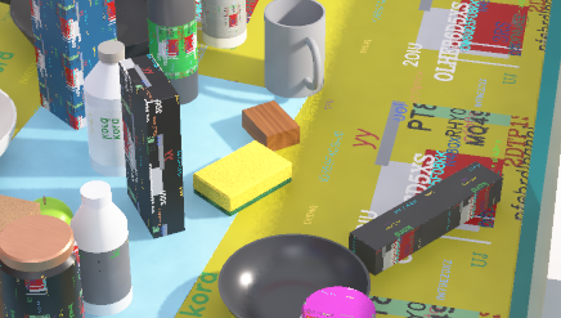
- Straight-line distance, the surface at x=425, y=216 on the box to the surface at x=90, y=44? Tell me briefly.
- I get 0.46 m.
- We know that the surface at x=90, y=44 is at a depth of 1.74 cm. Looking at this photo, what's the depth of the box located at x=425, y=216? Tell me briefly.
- 1.6 m, roughly.
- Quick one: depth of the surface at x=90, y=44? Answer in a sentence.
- It looks closer to 1.74 m, so I'd double-check that 1.74 cm.
